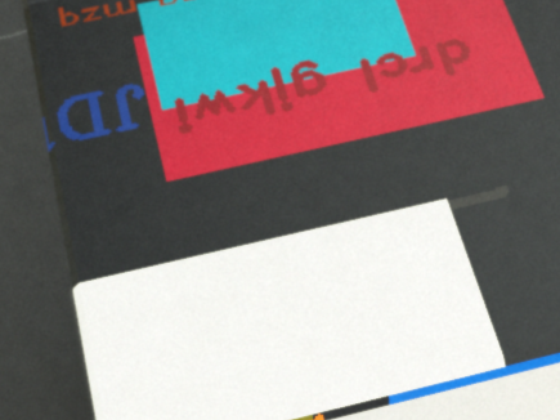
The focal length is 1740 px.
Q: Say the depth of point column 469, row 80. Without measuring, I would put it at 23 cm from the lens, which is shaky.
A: Around 20.5 cm.
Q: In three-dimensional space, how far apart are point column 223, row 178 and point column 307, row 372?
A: Roughly 2.8 cm.
